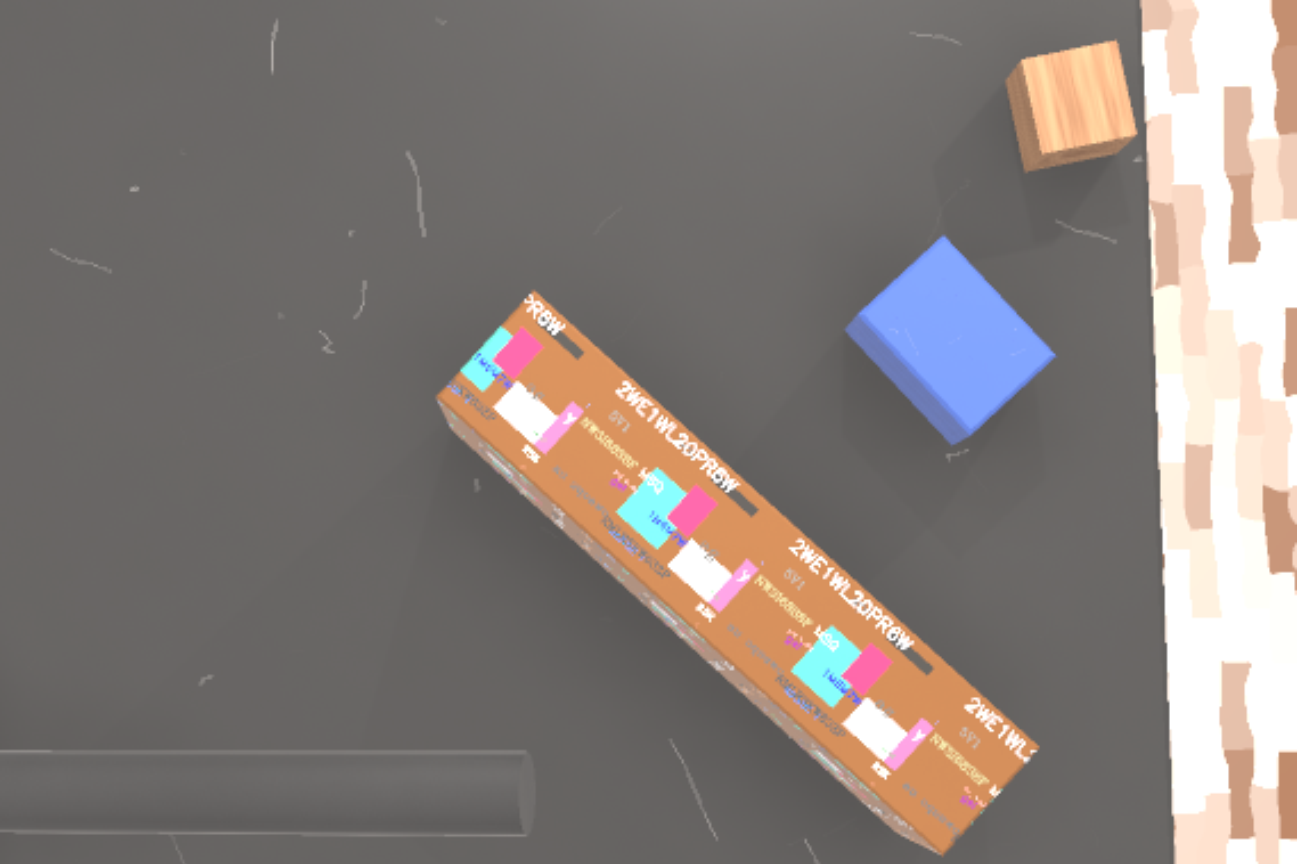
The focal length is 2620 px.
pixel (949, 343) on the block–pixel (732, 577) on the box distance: 10.8 centimeters
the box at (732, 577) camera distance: 65.4 centimeters
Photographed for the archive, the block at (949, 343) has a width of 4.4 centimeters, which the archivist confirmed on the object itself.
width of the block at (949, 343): 4.4 centimeters
